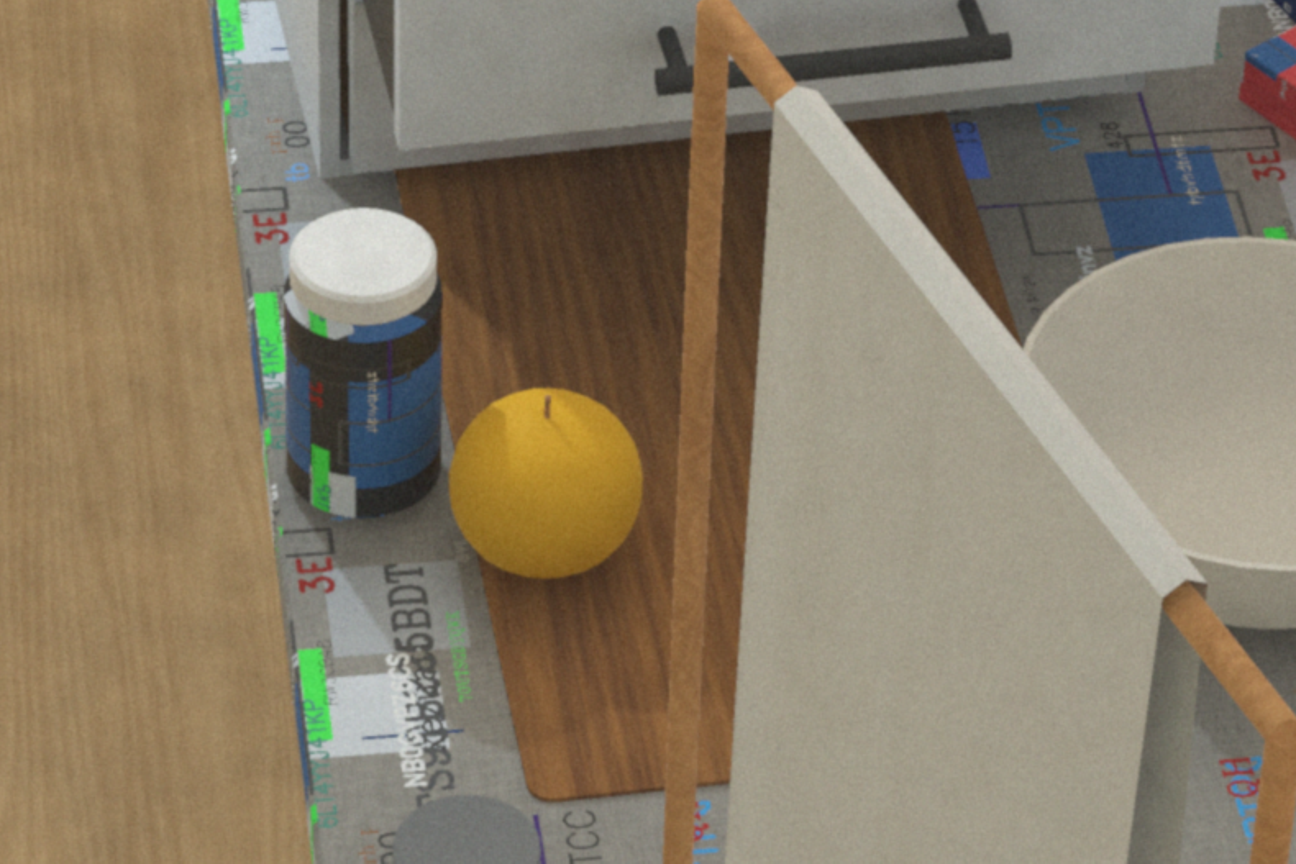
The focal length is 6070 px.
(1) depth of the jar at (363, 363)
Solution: About 7.7ft
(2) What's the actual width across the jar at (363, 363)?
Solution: About 0.2ft
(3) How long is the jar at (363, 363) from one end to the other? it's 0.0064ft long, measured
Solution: That 0.0064ft doesn't fit this picture. I'd estimate 0.4ft.
